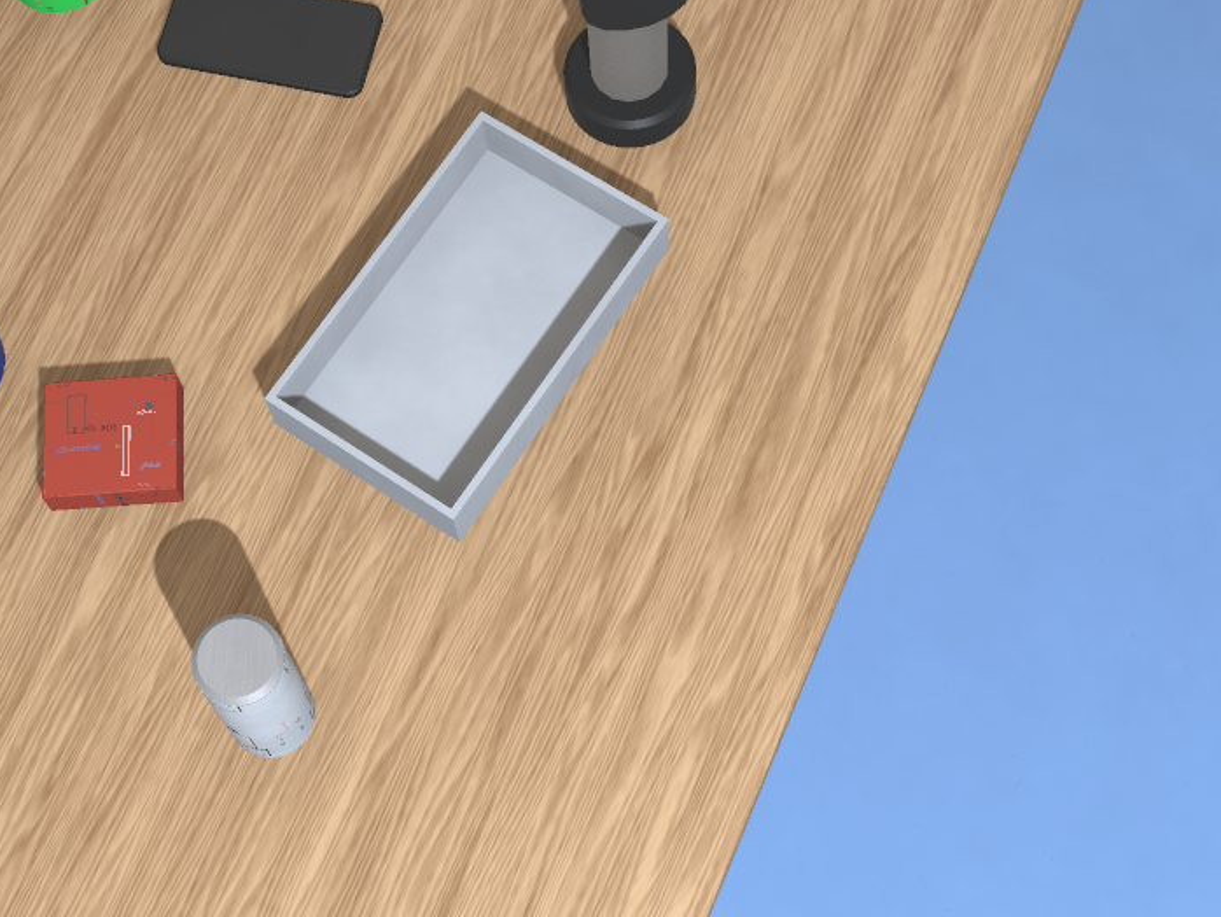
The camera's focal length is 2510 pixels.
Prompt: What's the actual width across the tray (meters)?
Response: 0.15

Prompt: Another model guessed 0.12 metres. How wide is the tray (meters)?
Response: 0.15

